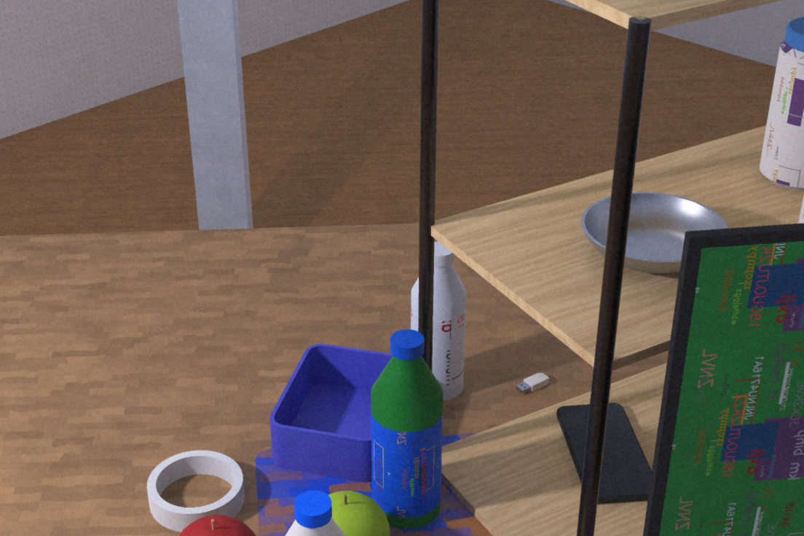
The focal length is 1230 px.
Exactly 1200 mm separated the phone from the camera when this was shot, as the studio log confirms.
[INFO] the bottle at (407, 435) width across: 63 mm
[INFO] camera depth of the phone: 1200 mm
